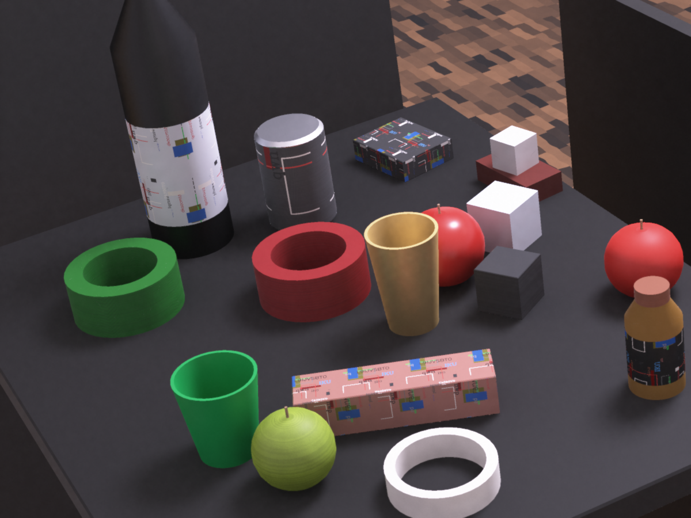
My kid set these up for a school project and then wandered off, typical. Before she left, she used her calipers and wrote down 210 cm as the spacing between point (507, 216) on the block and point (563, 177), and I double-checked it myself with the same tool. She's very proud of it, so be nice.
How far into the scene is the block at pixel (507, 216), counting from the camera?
Around 168 cm
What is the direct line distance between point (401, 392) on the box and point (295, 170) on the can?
Around 37 cm
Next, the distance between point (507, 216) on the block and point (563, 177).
210 cm
